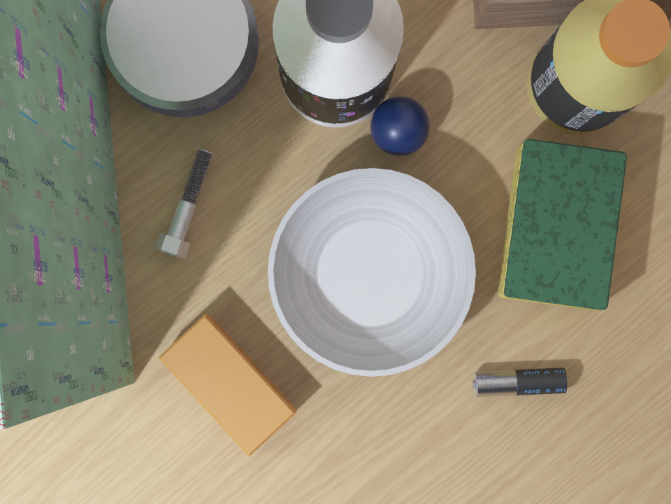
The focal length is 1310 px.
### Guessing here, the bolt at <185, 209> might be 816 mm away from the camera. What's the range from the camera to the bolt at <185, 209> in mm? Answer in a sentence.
I'd estimate 728 millimeters.

